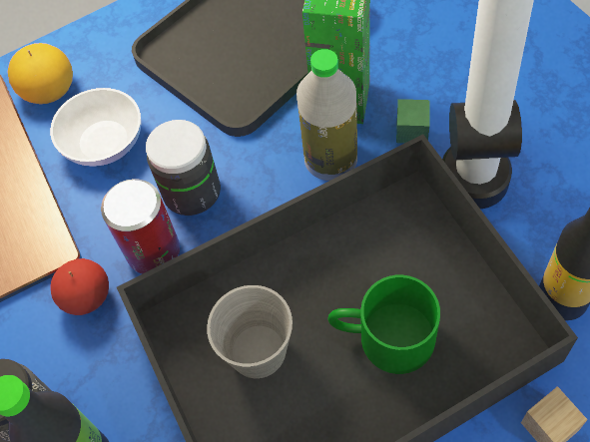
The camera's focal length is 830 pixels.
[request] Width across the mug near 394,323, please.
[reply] Looks like 9.5 cm.
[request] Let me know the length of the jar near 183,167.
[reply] Looks like 12.3 cm.
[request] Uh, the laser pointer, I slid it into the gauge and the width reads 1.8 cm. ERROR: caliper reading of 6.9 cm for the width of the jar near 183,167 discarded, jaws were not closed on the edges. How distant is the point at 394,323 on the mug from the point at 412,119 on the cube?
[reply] My estimate is 26.7 cm.
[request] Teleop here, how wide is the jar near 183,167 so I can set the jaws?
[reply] Approximately 7 cm.
